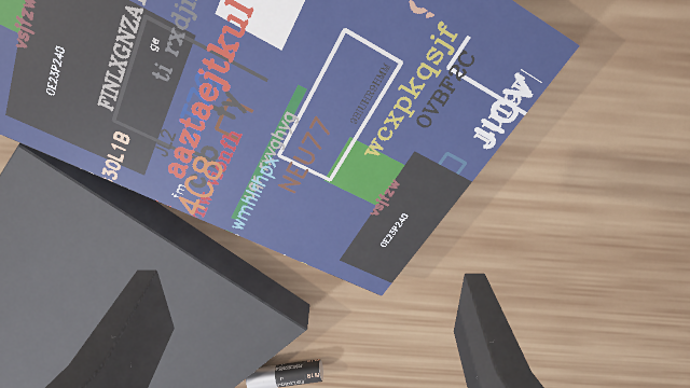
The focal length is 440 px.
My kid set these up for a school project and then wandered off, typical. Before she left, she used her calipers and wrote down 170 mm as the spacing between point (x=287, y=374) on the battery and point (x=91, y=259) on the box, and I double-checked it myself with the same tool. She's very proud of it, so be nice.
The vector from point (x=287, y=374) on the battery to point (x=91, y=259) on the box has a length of 170 mm.
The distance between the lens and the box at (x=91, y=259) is 276 mm.
